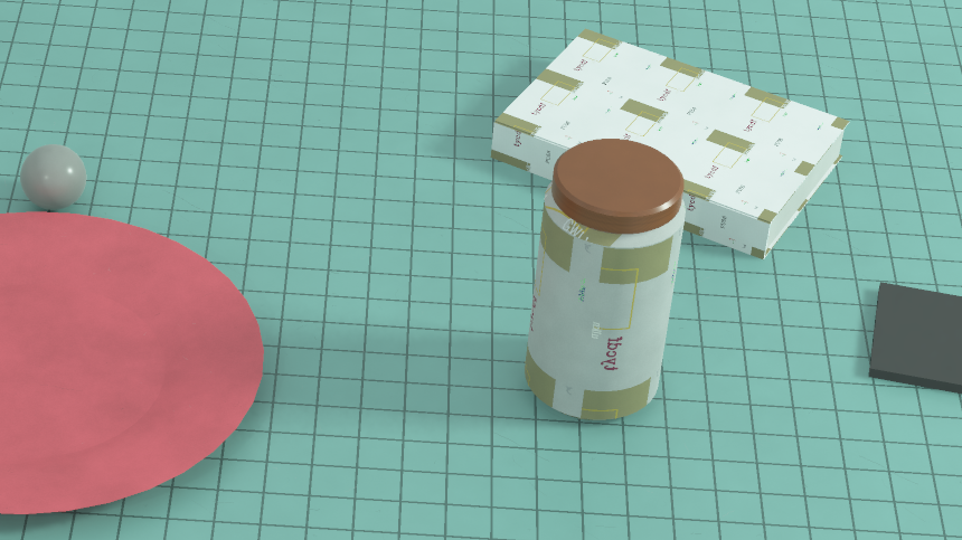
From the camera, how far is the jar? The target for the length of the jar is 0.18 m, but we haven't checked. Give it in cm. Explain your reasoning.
Real span ≈ 15.8 cm
Edges: (584, 418), (624, 140)
Span in pixels = sqrt((624 - 584)^2 + (418 - 140)^2) = 281 px
Focal length ≈ 2600 px
Depth = focal length * real span / span in pixels = 2600 * 15.8 / 281 = 146.2 cm
